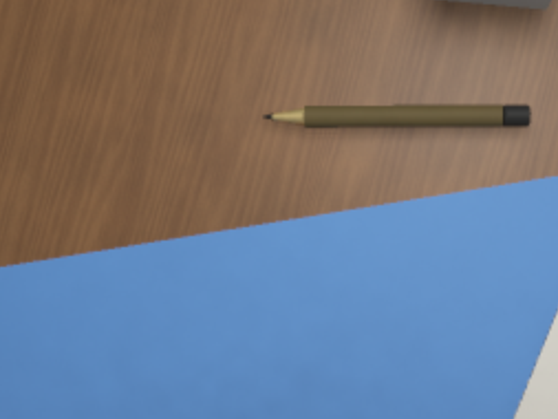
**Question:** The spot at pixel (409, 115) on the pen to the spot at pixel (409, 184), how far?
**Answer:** 30 millimeters

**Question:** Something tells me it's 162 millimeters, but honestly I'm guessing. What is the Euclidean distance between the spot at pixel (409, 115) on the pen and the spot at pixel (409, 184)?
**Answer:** 30 millimeters

